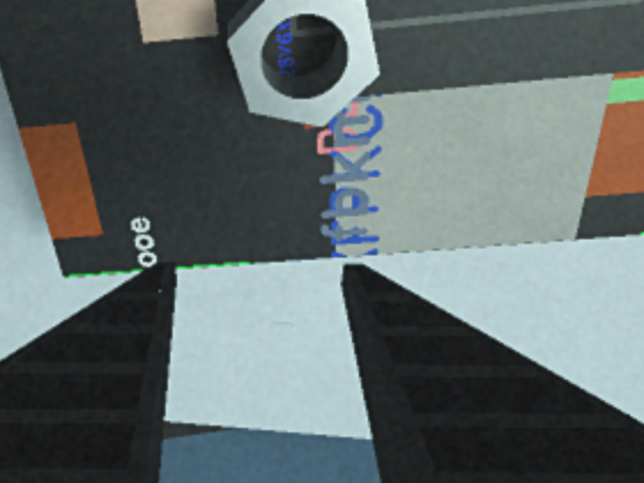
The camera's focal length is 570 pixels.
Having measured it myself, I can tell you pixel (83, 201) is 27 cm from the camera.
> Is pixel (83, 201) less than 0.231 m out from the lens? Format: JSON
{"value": false}
